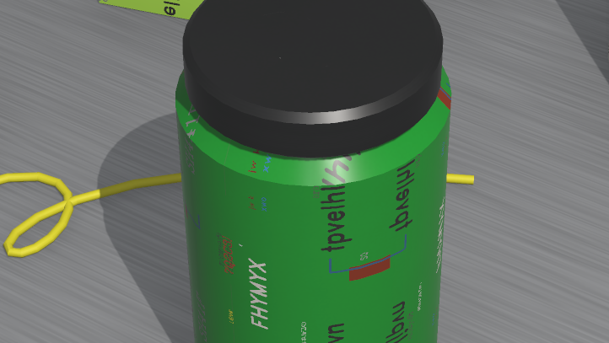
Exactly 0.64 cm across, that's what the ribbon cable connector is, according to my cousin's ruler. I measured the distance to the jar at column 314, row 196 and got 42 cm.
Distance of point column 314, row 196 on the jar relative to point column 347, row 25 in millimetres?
46
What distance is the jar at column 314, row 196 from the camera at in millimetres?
420
